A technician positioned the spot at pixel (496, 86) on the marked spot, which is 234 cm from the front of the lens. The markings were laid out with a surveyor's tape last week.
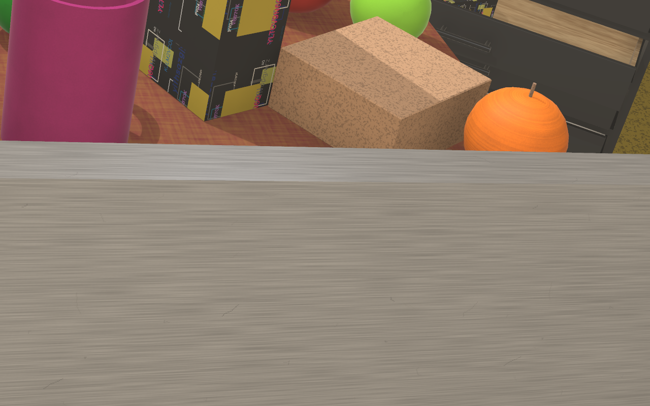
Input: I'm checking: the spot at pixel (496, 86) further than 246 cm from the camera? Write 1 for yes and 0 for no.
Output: 0
